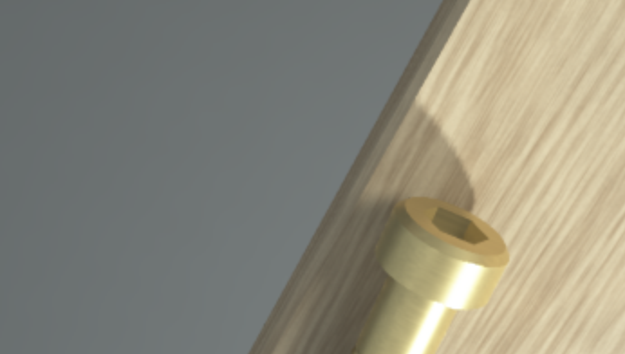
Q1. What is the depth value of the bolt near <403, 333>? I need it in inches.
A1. 7.7

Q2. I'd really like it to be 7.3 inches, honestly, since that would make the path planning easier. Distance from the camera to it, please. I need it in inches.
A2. 7.7

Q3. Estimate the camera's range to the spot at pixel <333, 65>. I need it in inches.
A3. 43

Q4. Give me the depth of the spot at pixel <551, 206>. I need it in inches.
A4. 8

